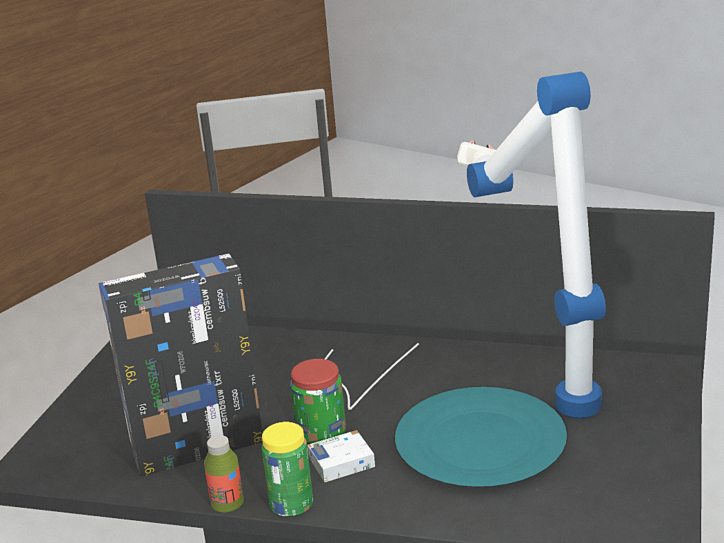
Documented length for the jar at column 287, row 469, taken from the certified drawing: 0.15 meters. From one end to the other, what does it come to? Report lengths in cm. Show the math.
Physical span = 15.0 cm (your figure)
No estimate is needed, so the answer is 15.0 cm.
